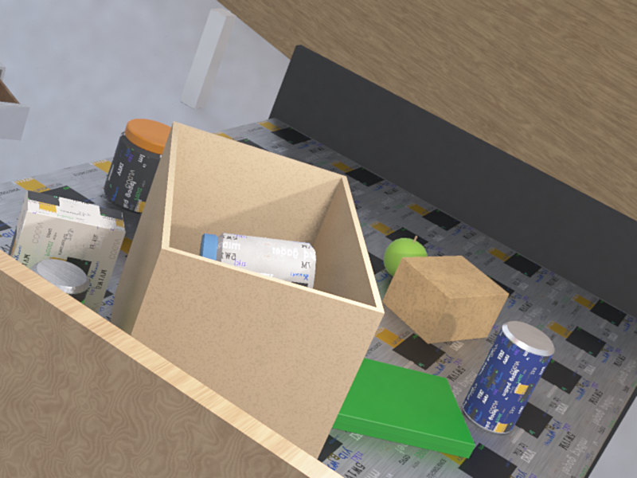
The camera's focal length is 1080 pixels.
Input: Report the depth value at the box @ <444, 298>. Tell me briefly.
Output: Around 1395 millimetres.
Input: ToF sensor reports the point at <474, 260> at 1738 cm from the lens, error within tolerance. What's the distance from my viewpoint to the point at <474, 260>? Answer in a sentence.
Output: That 1738 cm doesn't fit this picture. I'd estimate 1738 millimetres.
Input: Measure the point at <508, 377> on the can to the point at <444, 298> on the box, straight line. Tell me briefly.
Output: Roughly 183 millimetres in a straight line.
